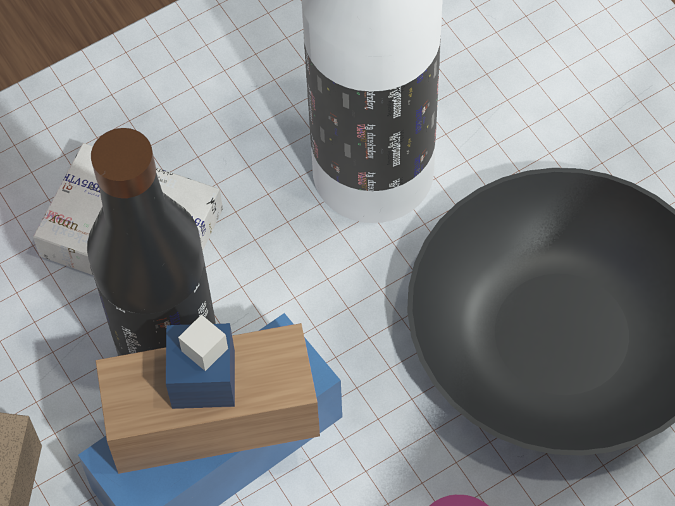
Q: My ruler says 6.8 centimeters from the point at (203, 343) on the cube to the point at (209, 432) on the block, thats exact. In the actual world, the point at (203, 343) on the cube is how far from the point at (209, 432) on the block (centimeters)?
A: 6.8
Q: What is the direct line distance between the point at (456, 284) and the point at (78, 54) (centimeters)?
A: 30
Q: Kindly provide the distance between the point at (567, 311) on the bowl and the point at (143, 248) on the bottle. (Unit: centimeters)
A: 29
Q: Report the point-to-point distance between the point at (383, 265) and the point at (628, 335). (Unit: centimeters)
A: 15.4
